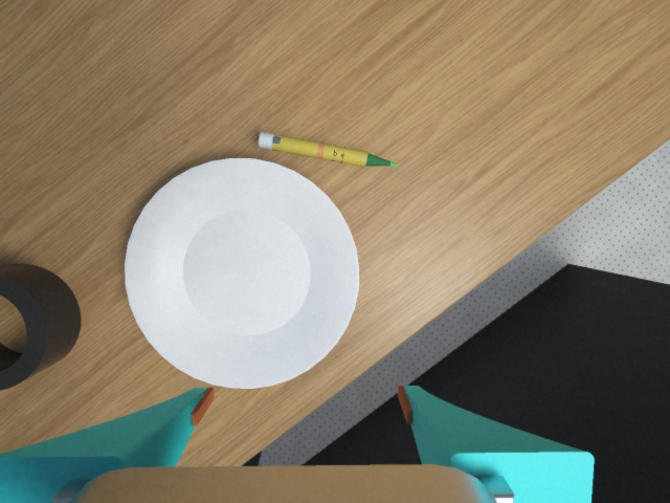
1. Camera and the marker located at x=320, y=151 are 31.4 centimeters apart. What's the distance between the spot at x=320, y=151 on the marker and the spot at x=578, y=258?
82.4 centimeters
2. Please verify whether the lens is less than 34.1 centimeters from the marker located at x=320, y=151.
yes
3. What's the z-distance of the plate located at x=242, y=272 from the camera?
33.2 centimeters
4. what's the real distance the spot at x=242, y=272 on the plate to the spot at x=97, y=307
13.4 centimeters
